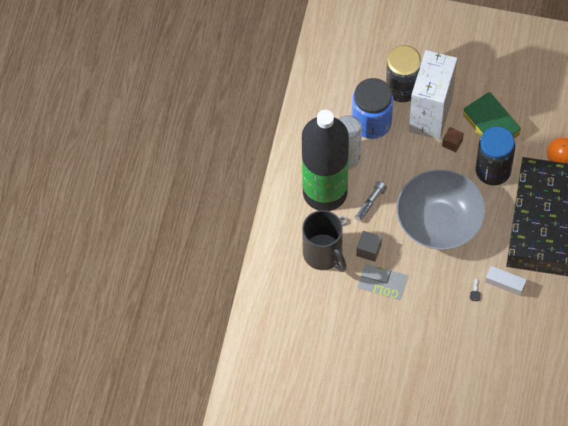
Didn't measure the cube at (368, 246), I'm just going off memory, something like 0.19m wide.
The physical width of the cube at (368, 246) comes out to 0.04m.
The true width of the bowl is 0.17m.
